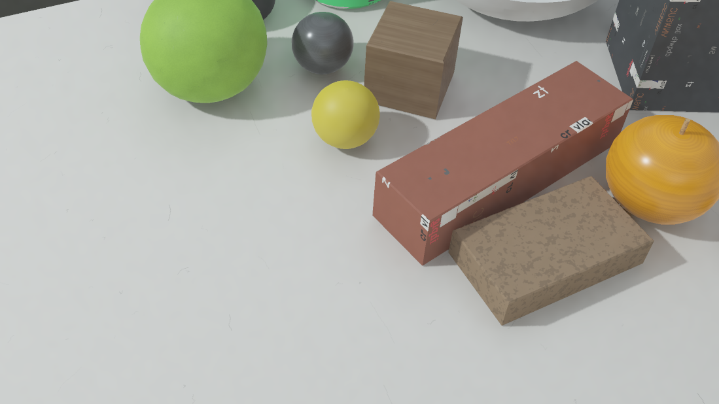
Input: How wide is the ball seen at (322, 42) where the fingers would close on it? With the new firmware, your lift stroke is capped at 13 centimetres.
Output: It measures about 4.1 centimetres.
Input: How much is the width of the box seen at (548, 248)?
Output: 5.6 centimetres
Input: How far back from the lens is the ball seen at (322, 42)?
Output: Roughly 53.1 centimetres from the viewpoint.
